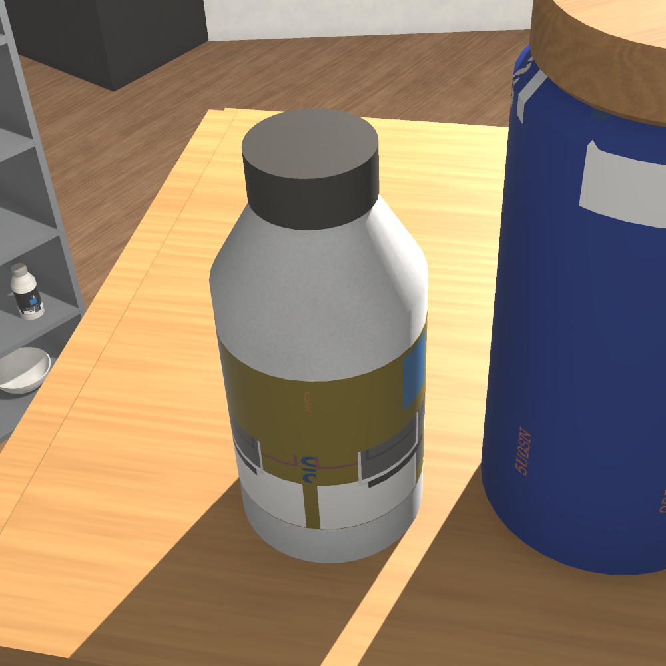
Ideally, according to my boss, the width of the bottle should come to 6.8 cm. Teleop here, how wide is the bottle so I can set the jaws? 5.1 cm.
